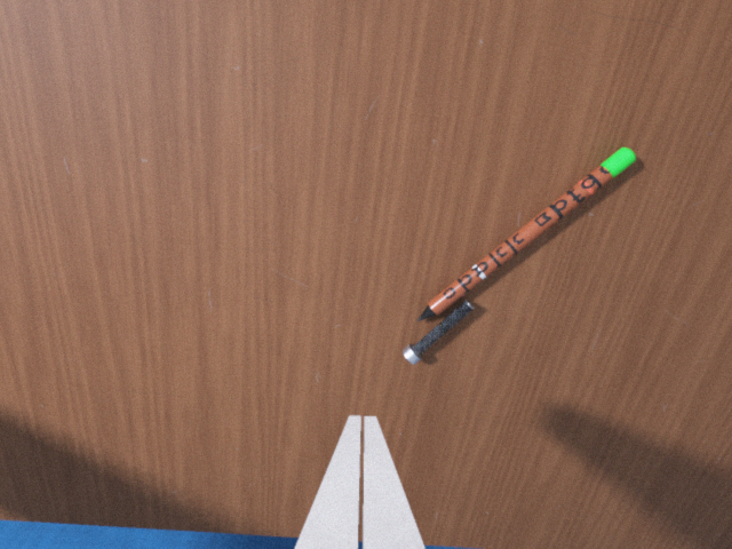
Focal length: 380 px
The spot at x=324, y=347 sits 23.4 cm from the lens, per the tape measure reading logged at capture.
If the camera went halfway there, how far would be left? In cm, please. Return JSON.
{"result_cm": 11.7}
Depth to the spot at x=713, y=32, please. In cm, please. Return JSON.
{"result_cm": 17.5}
